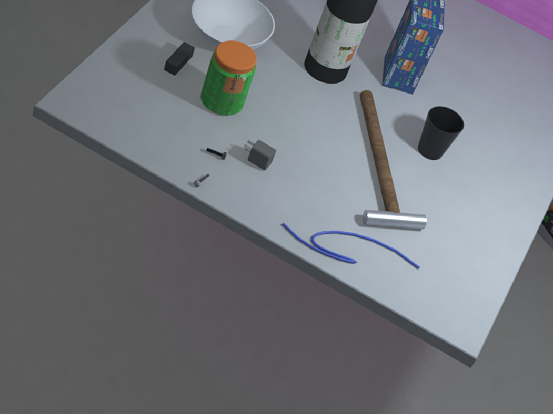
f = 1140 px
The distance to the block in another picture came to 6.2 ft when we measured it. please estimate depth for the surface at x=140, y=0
11.9 ft.
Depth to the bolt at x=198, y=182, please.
6.4 ft.
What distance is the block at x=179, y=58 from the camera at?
6.9 ft.
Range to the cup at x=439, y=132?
6.8 ft.
